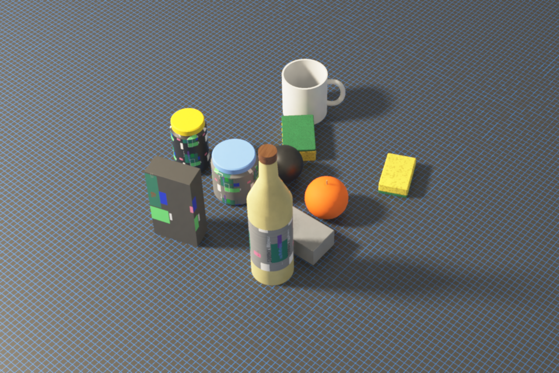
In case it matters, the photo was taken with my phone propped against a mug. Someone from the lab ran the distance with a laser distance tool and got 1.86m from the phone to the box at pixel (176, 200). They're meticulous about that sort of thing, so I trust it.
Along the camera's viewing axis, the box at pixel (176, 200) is 1.86m out.
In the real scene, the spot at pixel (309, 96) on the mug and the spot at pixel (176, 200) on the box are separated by 0.39m, point to point.
